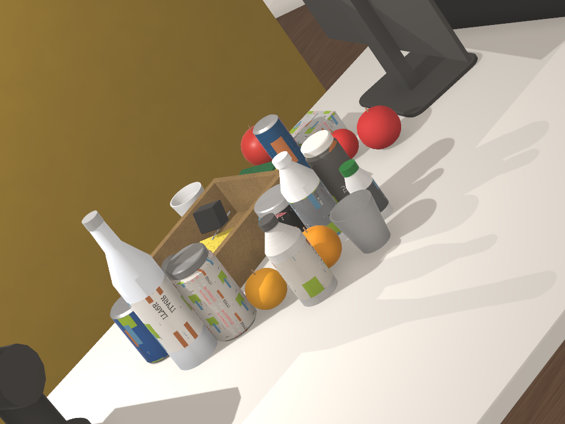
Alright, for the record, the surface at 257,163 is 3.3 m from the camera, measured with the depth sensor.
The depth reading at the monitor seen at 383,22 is 3.1 m.
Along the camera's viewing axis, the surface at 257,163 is 3.3 m out.
